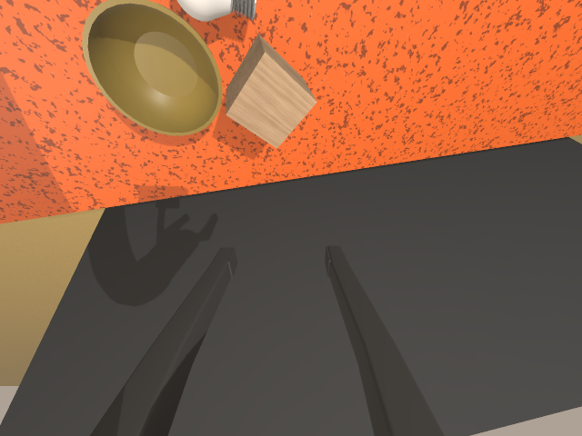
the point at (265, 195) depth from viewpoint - 739 mm.
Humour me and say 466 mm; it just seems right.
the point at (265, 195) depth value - 739 mm.
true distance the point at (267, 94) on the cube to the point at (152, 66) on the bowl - 106 mm.
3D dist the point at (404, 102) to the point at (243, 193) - 582 mm.
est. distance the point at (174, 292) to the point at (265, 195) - 389 mm.
